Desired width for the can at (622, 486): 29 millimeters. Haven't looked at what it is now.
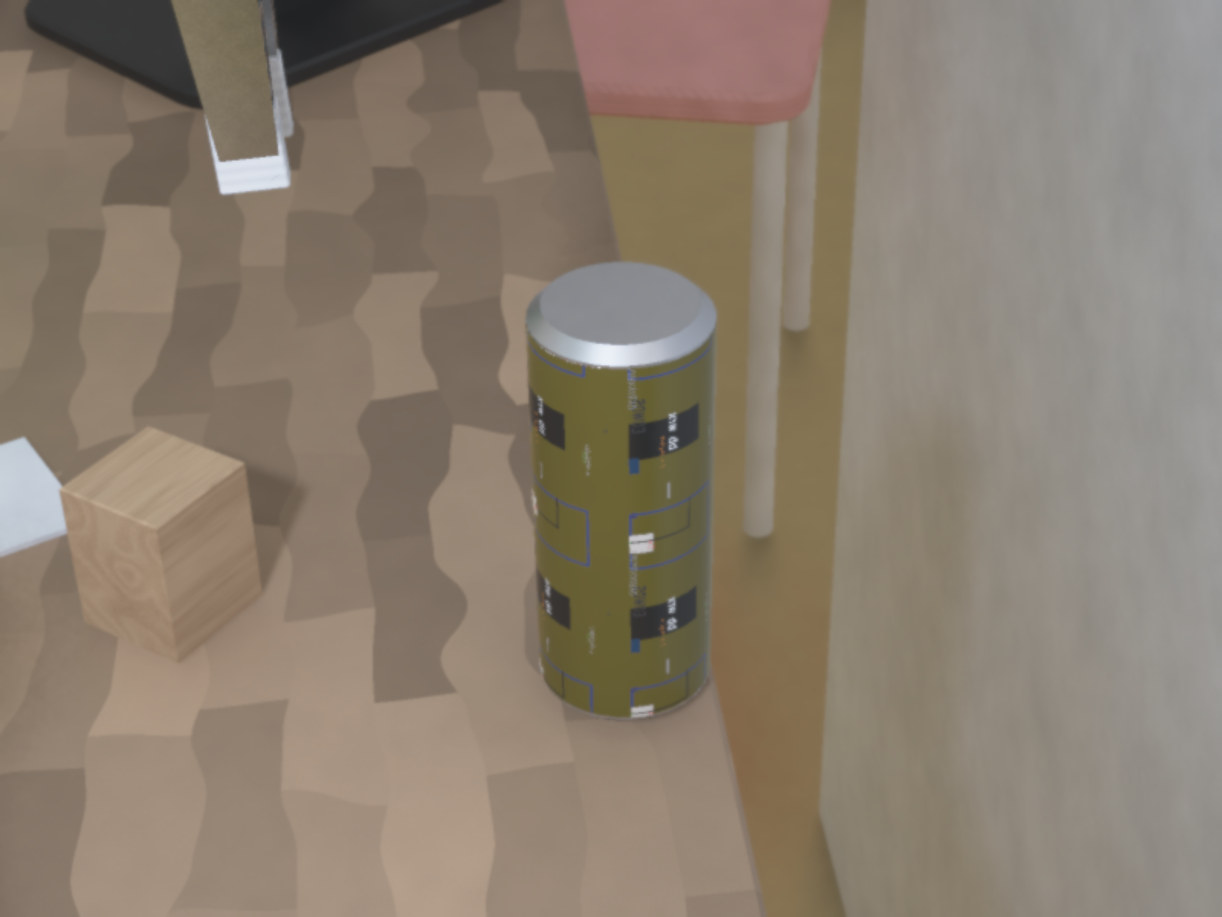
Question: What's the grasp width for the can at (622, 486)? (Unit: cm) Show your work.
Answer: Depth ≈ 61.5 cm
Opposite edges: (533, 491), (712, 491)
Apparent size = 712 - 533 = 179 px
Focal length ≈ 2150 px
Real size = depth * apparent size / focal length = 61.5 * 179 / 2150 = 5.1 cm
